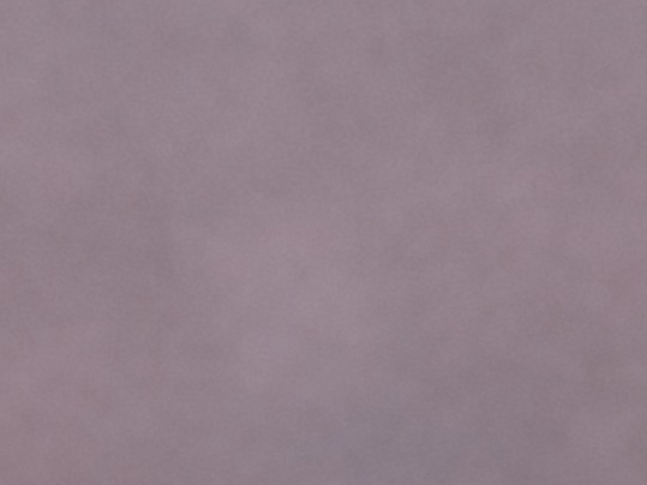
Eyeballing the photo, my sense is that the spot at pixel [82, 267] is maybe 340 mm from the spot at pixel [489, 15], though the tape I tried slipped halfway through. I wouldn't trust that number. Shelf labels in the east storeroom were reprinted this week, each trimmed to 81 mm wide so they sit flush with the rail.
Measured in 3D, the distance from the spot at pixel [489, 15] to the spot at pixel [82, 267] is 99 mm.
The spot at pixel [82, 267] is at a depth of 430 mm.
